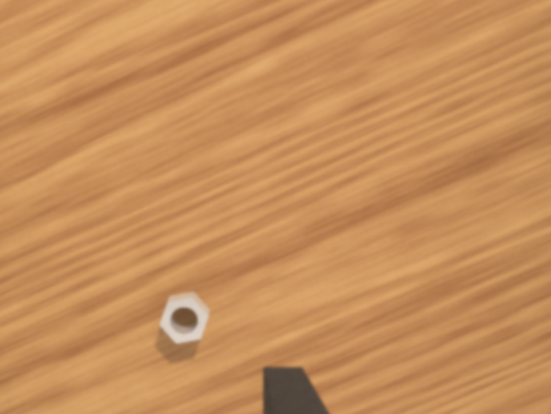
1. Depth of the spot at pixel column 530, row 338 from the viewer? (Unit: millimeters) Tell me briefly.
The depth is 145 mm.
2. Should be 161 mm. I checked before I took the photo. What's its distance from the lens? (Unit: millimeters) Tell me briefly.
161 mm from the camera.
